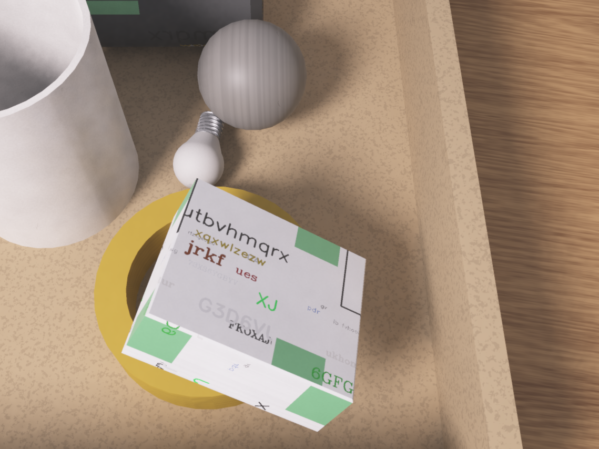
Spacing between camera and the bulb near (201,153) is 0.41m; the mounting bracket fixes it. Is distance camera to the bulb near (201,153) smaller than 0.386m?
No

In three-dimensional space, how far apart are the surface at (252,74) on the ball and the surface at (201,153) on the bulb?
0.056m

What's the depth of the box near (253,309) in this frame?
0.301m

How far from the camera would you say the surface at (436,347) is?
0.38m

